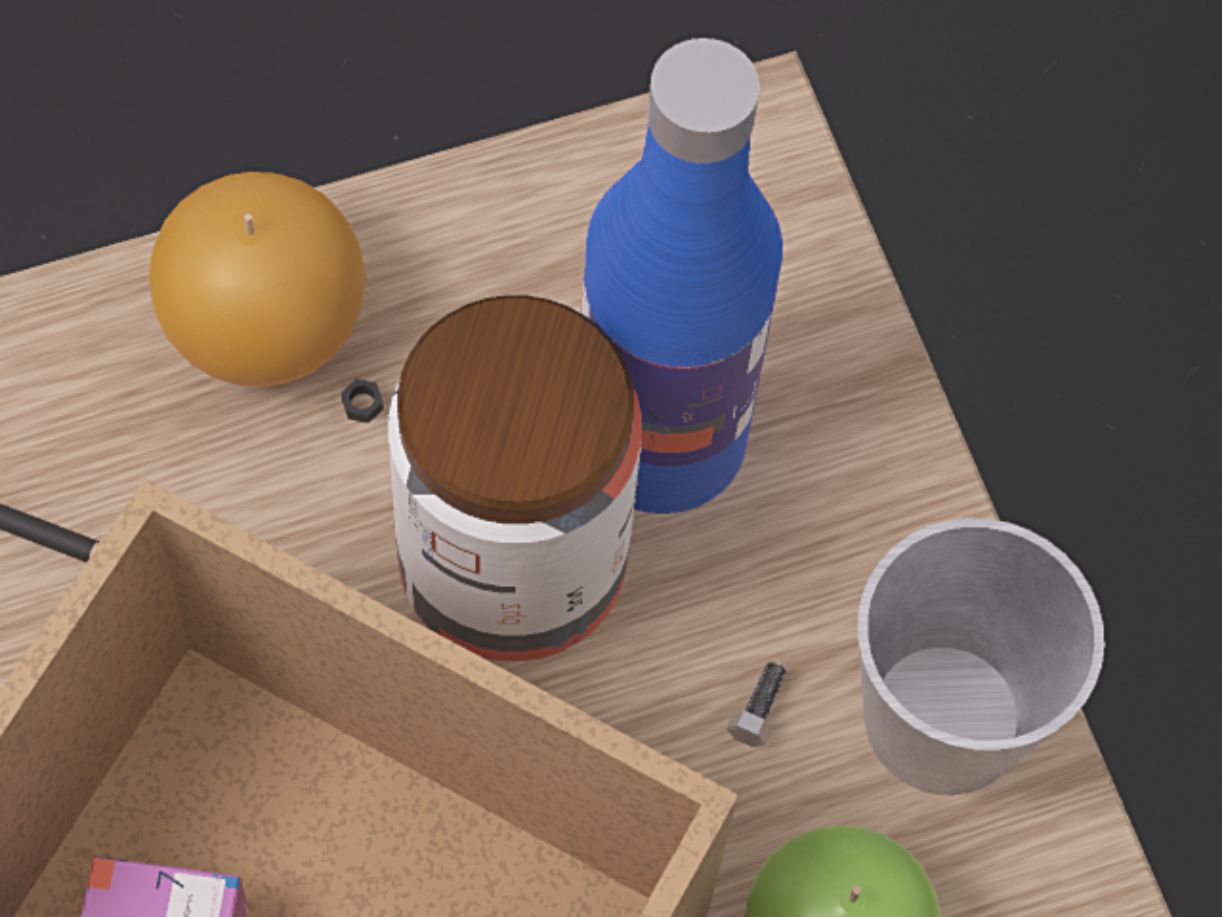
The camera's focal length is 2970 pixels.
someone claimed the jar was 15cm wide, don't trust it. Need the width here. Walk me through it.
Depth ~ 90.0 cm
Edges: (392, 477), (636, 477)
Span in the image = 636 - 392 = 244 px
True span = depth * span in the image / focal length = 90.0 * 244 / 2970 = 7.4 cm
